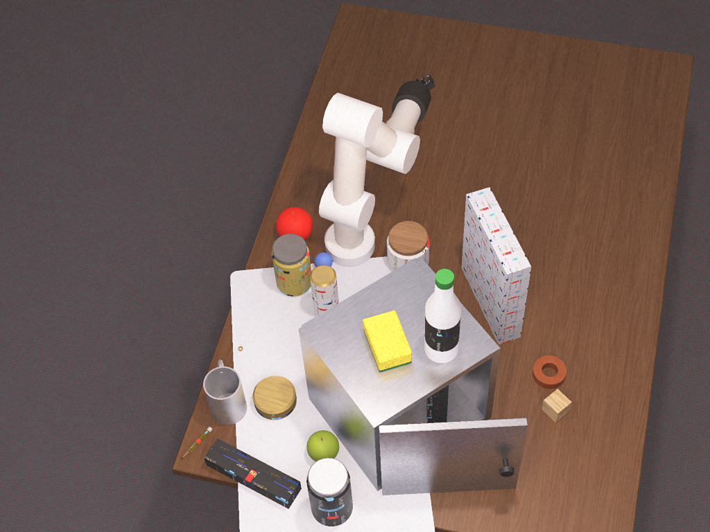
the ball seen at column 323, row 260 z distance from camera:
2.5 metres
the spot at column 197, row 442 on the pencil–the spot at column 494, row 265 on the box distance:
0.67 metres
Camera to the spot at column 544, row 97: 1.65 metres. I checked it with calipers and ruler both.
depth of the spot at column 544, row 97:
1.65 metres
